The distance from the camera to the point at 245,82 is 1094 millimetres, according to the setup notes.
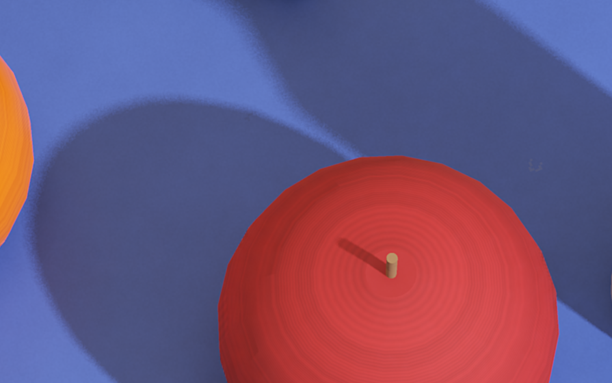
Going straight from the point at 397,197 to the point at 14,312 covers 155 millimetres.
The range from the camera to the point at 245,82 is 1094 millimetres.
